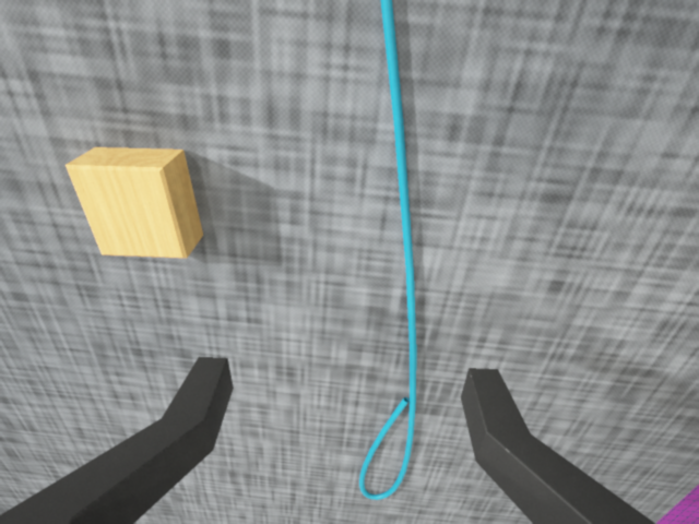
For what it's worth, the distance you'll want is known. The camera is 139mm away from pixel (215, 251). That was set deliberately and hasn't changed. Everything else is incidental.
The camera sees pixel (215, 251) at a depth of 139mm.
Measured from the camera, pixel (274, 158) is 119mm away.
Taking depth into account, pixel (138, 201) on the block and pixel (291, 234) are 44mm apart.
